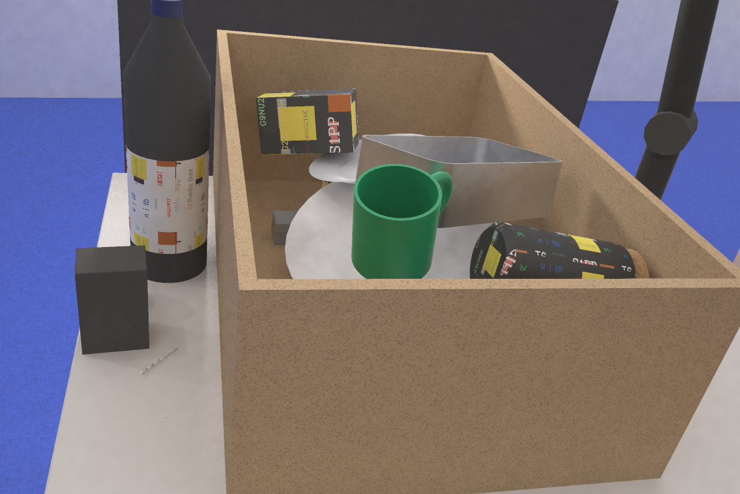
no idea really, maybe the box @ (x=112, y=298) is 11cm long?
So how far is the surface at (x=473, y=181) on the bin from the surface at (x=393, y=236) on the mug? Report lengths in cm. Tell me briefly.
Roughly 14.3cm.
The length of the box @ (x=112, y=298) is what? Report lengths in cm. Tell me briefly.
Approximately 10.5cm.
